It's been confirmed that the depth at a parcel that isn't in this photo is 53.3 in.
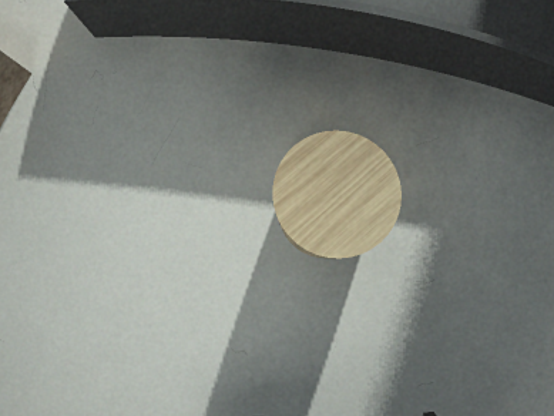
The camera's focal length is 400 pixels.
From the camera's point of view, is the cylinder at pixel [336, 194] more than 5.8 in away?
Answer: No.
